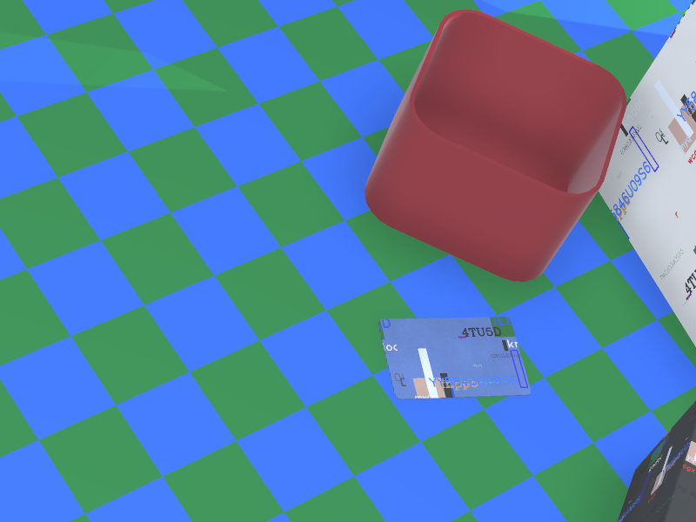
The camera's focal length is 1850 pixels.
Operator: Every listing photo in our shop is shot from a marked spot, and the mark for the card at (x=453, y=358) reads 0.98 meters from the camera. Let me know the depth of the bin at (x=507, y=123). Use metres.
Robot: 1.071 meters
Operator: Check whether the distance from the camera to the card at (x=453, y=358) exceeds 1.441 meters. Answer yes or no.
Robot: No
